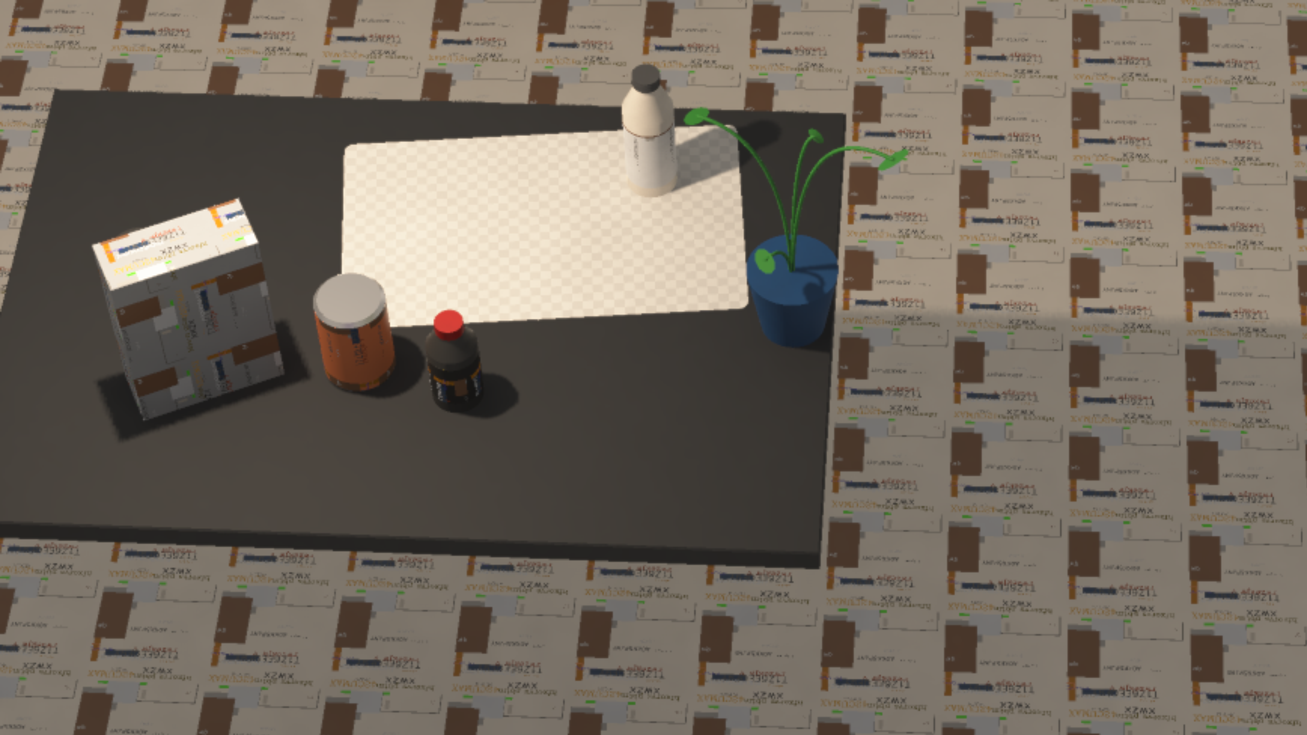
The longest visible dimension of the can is 0.4 feet.
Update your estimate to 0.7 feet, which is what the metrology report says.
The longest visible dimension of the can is 0.7 feet.
